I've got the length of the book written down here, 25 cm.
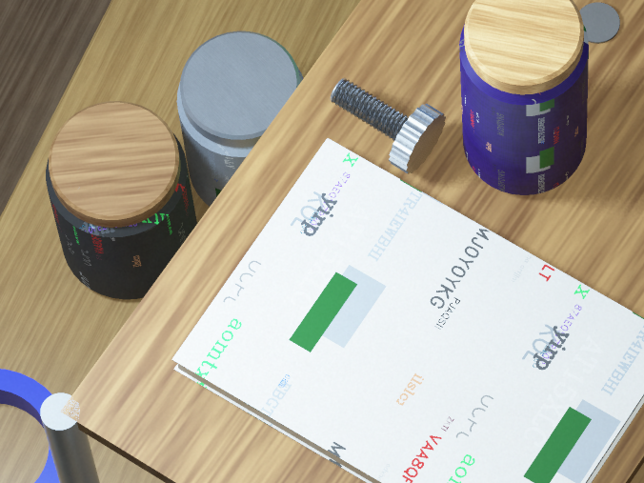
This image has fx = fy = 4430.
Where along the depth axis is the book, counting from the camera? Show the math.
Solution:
Real size ≈ 25.0 cm (given)
Edges: (249, 250), (606, 459)
Size in the image = √((606 − 249)² + (459 − 250)²) = 414 px
Depth = focal length × real size / size in the image = 4430 × 25.0 / 414 = 267.5 cm
